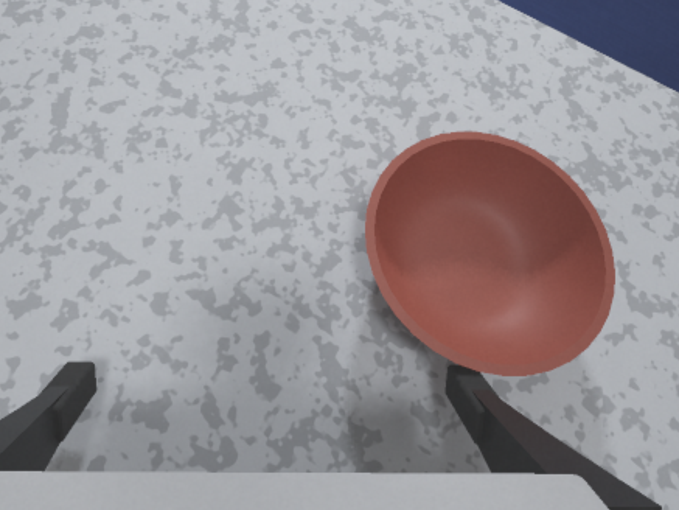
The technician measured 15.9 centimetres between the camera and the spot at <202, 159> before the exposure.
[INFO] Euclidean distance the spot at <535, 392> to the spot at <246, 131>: 14.1 centimetres
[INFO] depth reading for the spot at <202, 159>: 15.9 centimetres
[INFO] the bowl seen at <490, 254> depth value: 16.6 centimetres
